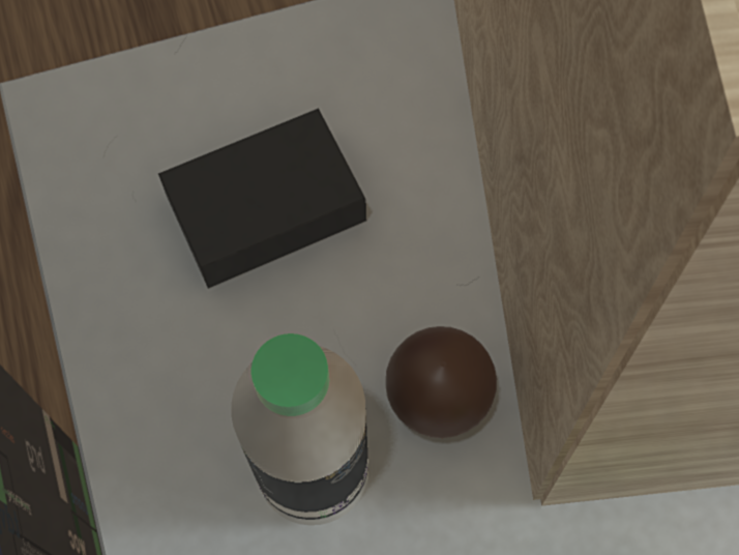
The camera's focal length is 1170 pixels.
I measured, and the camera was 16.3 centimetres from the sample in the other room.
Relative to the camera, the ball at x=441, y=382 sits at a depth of 56.5 centimetres.
